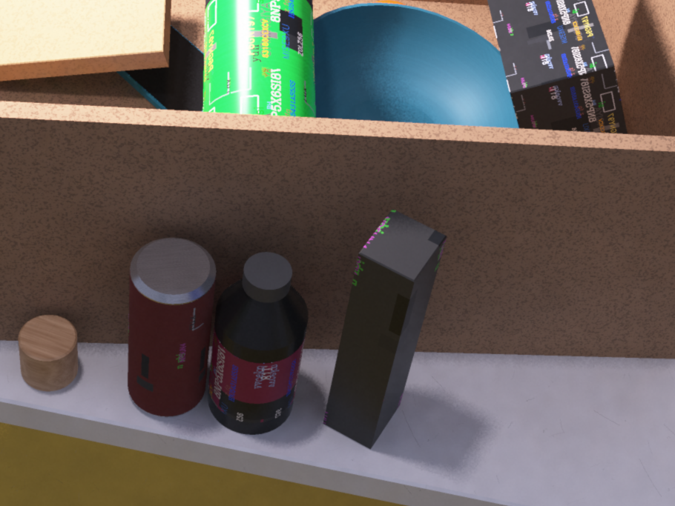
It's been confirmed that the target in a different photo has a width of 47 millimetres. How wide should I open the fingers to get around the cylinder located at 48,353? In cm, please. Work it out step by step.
Depth ≈ 94.7 cm
Opposite edges: (19, 353), (77, 353)
Span in the image = 77 - 19 = 58 px
Focal length ≈ 1430 px
Physical span = depth · span in the image / focal length = 94.7 · 58 / 1430 = 3.8 cm
